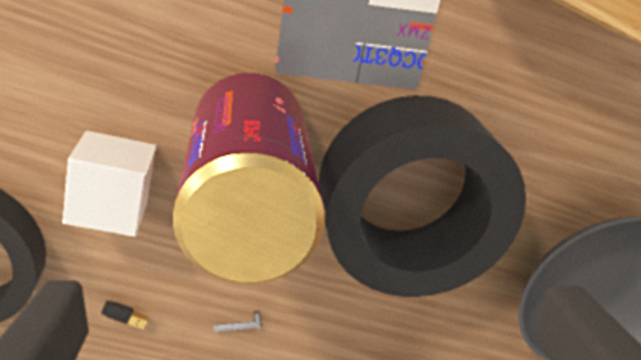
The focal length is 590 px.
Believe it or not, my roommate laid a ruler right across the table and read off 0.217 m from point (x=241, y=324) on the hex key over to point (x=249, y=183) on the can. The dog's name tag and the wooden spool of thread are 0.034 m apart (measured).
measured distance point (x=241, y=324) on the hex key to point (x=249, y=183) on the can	0.217 m
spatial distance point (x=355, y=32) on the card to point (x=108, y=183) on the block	0.165 m
